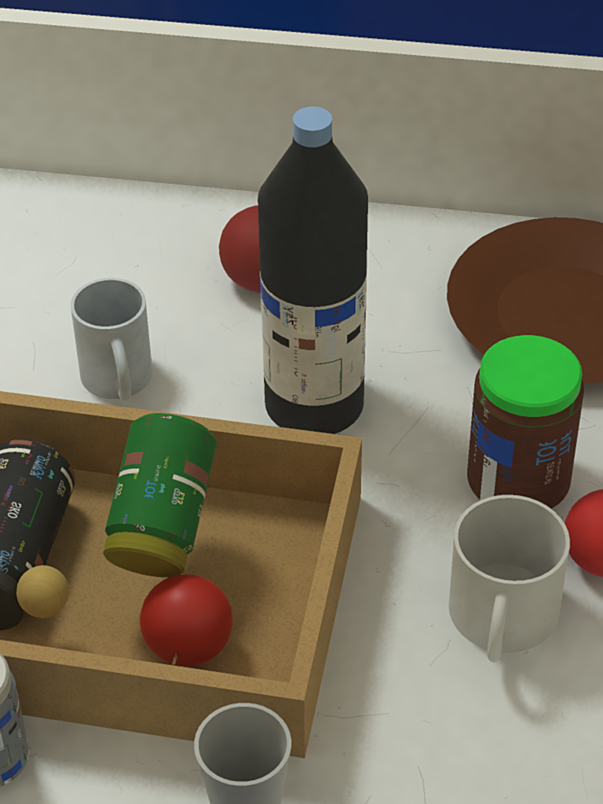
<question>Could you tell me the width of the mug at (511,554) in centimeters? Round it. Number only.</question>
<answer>9</answer>
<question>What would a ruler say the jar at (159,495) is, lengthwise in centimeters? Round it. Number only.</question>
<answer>13</answer>
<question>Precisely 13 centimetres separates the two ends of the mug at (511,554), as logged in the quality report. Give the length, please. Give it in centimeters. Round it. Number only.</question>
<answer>13</answer>
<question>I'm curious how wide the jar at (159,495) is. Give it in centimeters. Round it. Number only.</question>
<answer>7</answer>
